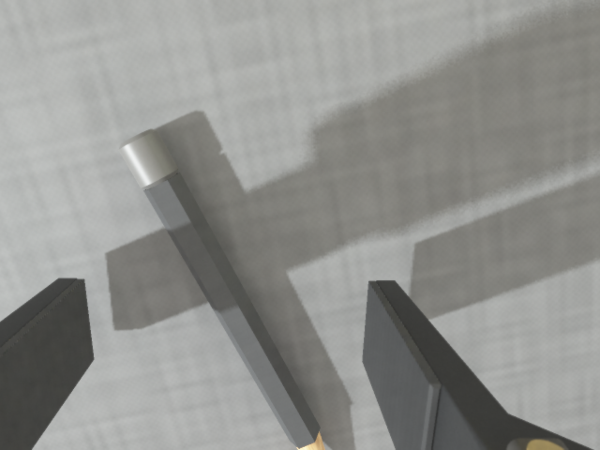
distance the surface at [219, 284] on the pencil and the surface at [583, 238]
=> 4 inches
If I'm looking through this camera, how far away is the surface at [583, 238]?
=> 4.9 inches
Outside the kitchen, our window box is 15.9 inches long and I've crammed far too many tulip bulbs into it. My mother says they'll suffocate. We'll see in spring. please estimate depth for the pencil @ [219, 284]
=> 4.1 inches
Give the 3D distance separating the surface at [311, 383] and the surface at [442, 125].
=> 3.3 inches
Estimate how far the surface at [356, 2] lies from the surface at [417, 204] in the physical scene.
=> 2.1 inches
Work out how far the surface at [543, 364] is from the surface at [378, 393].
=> 2.7 inches
